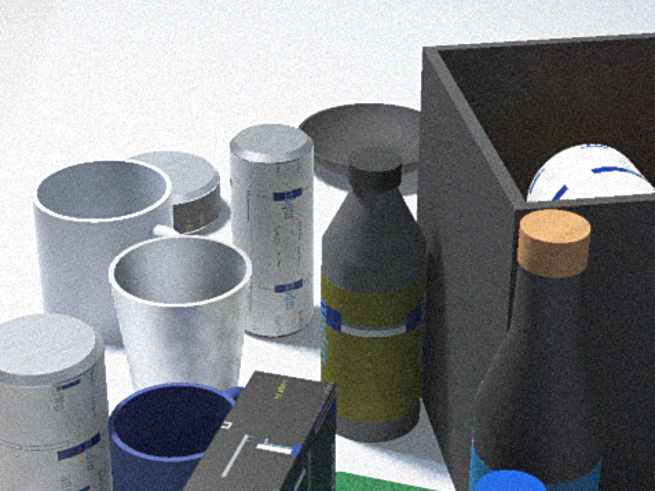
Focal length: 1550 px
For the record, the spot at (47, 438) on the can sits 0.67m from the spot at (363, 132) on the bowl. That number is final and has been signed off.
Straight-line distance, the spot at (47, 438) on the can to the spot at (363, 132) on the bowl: 0.67m.
